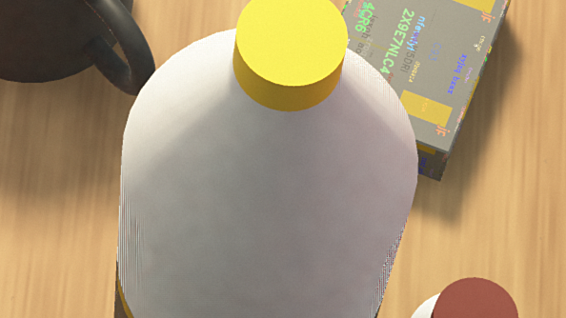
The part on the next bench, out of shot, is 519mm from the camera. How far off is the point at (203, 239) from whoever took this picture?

Estimated at 724mm.

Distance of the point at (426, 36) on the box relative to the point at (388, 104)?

Around 265mm, point to point.

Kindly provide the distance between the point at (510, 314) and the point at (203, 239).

I'd say 193mm.

